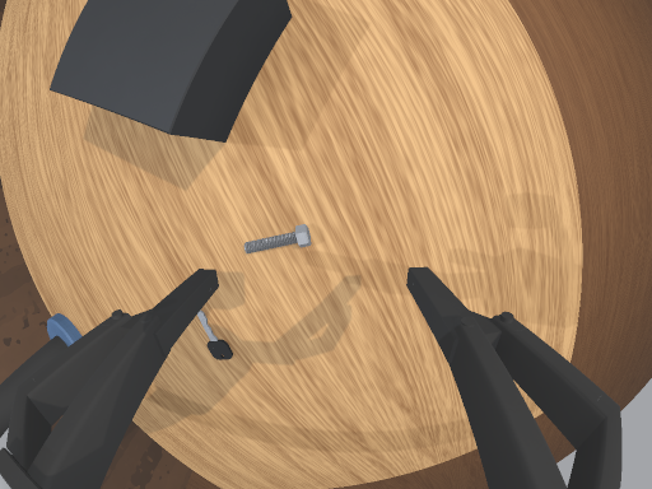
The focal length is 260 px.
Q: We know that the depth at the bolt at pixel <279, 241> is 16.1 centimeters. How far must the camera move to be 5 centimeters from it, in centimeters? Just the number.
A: 11.1
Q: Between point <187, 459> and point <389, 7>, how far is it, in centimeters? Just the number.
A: 61.8
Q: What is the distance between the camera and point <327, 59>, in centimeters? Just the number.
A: 13.4
